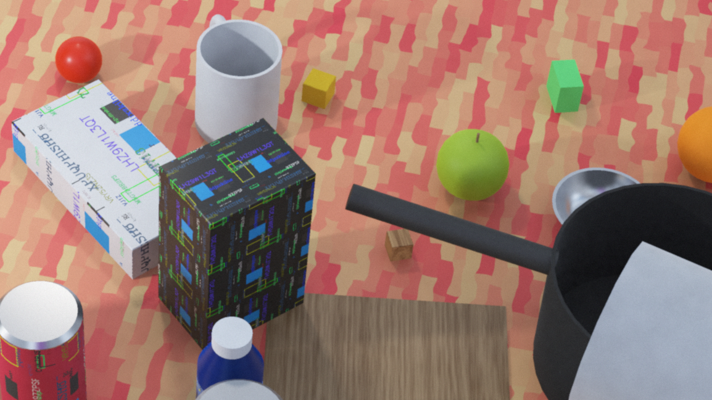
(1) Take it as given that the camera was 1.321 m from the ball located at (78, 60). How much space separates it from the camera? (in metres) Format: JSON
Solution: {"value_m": 1.321}
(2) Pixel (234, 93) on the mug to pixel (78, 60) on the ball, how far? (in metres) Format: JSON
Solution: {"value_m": 0.124}
